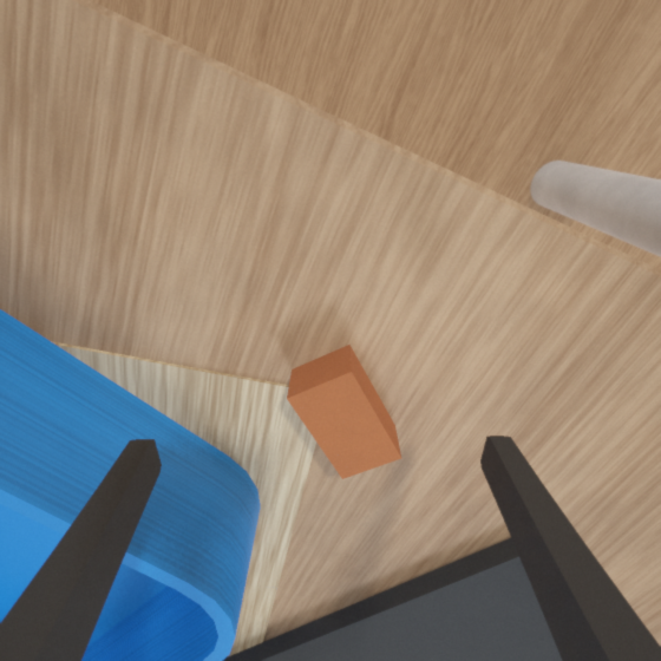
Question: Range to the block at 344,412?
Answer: Roughly 155 millimeters.

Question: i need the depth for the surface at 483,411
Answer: I'd say 179 millimeters.

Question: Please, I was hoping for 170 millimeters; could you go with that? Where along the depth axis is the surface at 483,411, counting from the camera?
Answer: Somewhere near 179 millimeters.

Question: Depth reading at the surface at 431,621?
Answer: Roughly 249 millimeters.

